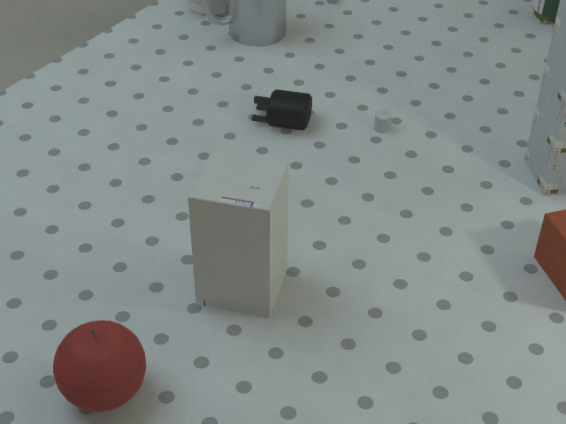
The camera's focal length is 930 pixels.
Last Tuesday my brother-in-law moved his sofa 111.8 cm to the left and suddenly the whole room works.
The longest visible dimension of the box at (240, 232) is 14 cm.
